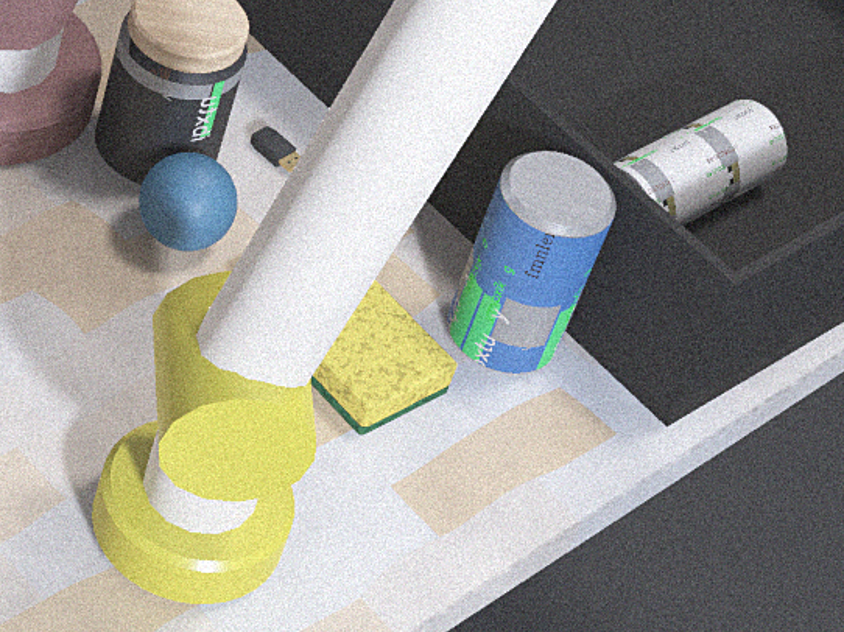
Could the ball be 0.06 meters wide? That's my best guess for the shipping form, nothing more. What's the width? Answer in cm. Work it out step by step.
Distance from the camera: about 164.6 cm
Opposite edges: (153, 166), (223, 236)
Apparent size = sqrt((223 - 153)^2 + (236 - 166)^2) = 99 px
Focal length: about 2910 px
True size = distance from the camera * apparent size / focal length = 164.6 * 99 / 2910 = 5.6 cm
